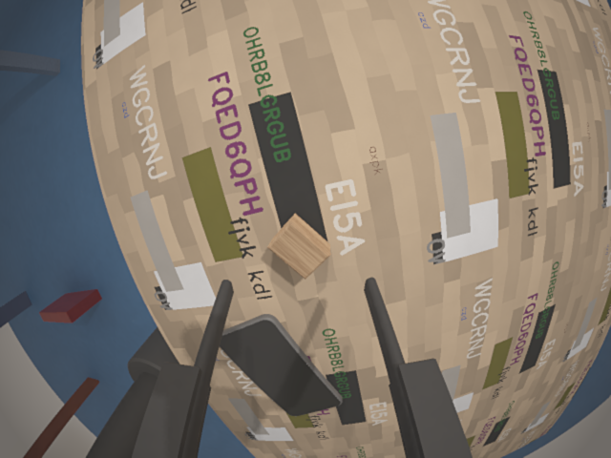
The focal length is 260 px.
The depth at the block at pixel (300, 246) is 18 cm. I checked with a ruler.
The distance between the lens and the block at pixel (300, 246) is 18 cm.
